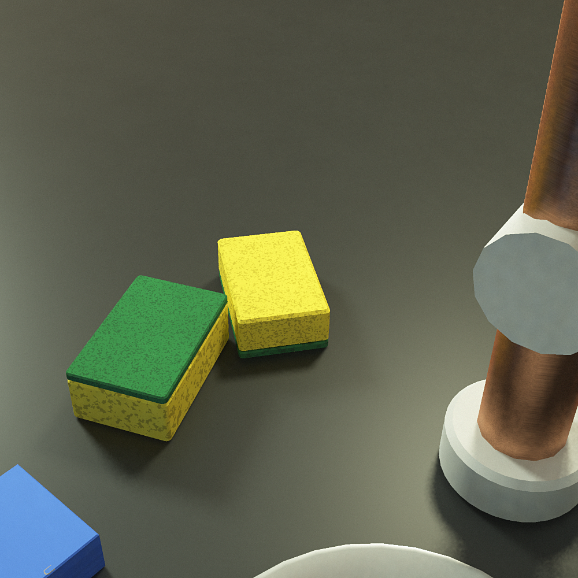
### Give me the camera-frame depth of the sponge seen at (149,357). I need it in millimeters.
Roughly 542 millimetres.

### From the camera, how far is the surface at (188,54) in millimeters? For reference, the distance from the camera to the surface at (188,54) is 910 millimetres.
910 millimetres.

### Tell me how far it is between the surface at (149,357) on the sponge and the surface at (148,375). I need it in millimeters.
Roughly 15 millimetres.

